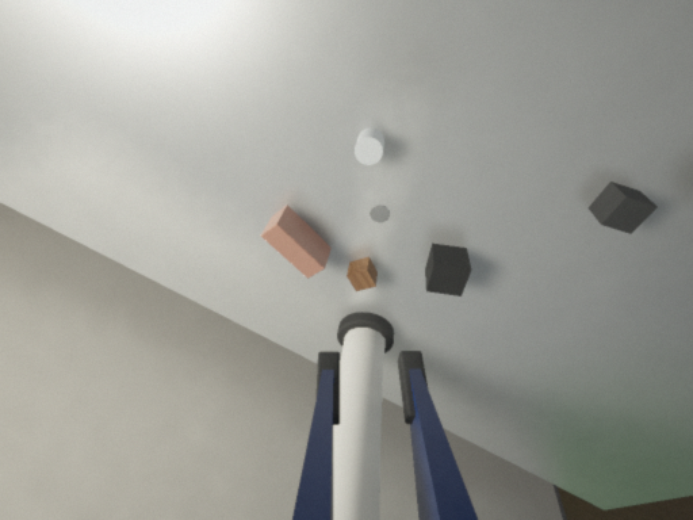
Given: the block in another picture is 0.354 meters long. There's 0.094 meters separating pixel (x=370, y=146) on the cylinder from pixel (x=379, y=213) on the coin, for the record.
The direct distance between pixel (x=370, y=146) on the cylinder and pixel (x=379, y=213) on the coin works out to 0.094 meters.
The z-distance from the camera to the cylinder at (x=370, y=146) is 0.335 meters.
